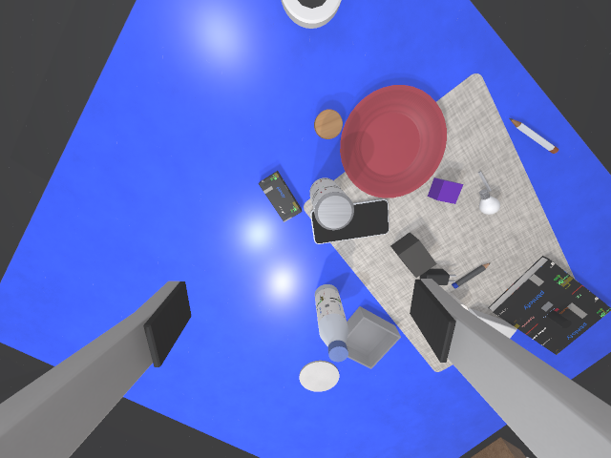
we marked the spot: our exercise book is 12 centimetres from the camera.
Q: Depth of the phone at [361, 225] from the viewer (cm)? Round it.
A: approximately 48 centimetres
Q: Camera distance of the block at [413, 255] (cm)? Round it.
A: approximately 47 centimetres
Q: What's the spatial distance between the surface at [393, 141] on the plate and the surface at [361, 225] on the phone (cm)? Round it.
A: approximately 16 centimetres
